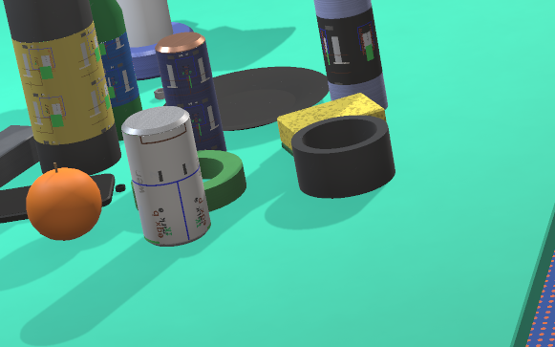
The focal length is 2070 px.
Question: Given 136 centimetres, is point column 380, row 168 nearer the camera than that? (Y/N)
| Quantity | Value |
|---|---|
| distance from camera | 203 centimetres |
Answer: N

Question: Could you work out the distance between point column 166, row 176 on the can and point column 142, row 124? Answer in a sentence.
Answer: Taking depth into account, point column 166, row 176 on the can and point column 142, row 124 are 5 centimetres apart.

